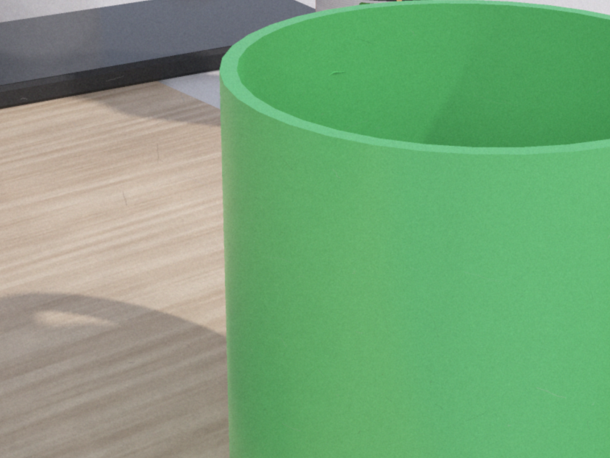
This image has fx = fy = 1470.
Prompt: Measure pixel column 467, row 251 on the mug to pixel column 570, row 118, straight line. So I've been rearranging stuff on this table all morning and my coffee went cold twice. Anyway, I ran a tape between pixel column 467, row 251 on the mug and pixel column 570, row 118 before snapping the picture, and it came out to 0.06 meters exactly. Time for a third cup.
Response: 0.06 meters.

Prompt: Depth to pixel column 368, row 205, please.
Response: 0.163 meters.

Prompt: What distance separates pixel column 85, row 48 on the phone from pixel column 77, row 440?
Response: 0.183 meters.

